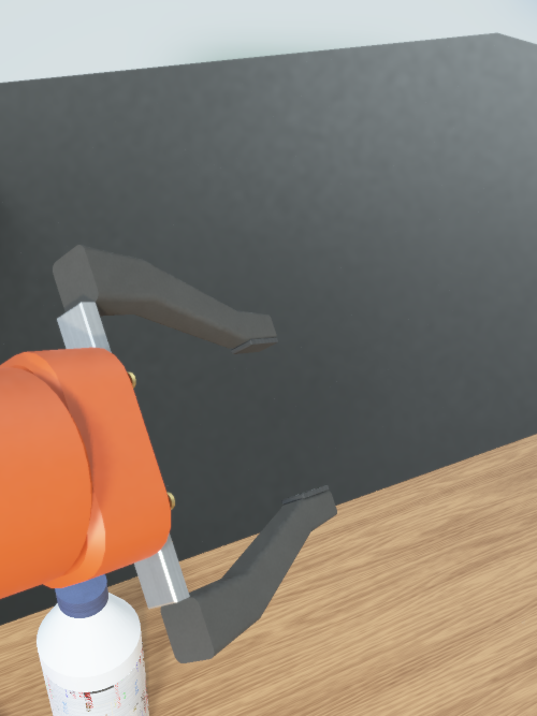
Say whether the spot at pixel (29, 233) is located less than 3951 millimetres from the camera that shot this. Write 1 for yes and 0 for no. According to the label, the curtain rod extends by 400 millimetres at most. 1.
